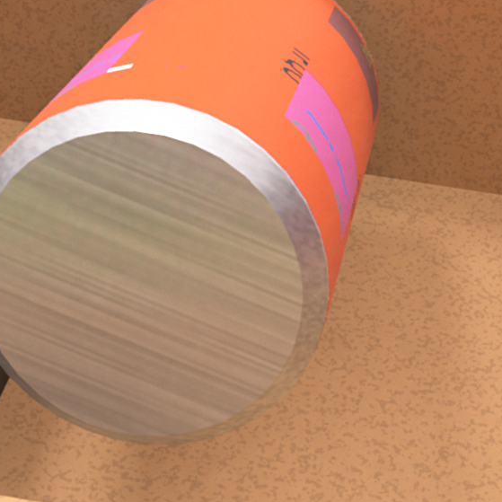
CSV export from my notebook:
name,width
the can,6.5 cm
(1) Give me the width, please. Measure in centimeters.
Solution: No need to estimate: it's 6.5 centimeters.
